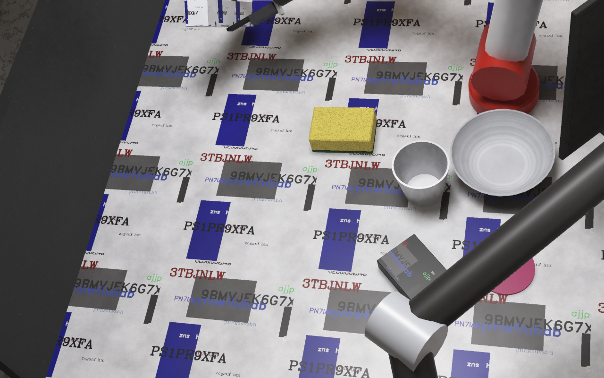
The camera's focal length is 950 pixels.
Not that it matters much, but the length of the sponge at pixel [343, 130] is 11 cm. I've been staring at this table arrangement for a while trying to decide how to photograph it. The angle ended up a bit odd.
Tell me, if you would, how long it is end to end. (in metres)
0.11 m.
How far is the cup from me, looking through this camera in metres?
Approximately 1.55 m.
